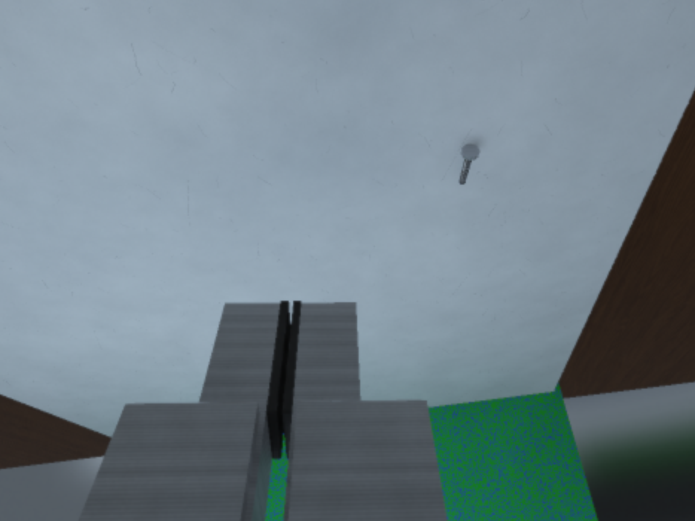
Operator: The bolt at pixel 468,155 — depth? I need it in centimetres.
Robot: 34.4 cm
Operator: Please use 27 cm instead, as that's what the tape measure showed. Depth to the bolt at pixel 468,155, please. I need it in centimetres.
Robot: 27 cm
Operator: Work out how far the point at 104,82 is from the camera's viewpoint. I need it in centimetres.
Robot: 22.8 cm
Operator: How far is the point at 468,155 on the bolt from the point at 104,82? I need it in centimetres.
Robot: 17.2 cm
